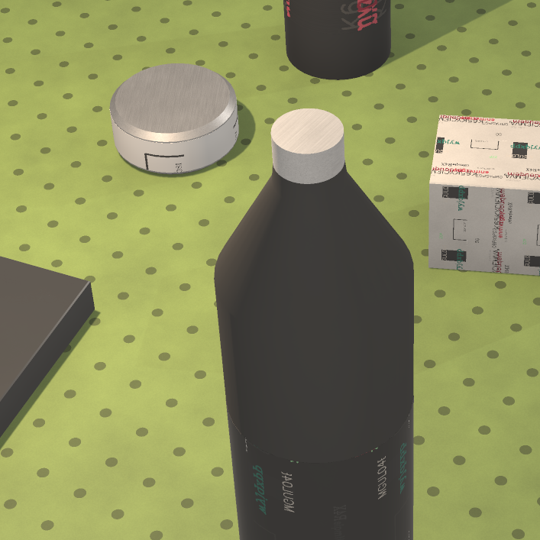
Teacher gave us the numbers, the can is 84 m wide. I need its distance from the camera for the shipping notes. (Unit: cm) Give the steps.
84 m can't be right, so I'll go by the picture.
Physical span ≈ 8.4 cm
Endpoints: (111, 118), (237, 118)
Span in pixels = 237 - 111 = 126 px
Focal length ≈ 1810 px
Depth = focal length · physical span / span in pixels = 1810 · 8.4 / 126 = 120.7 cm
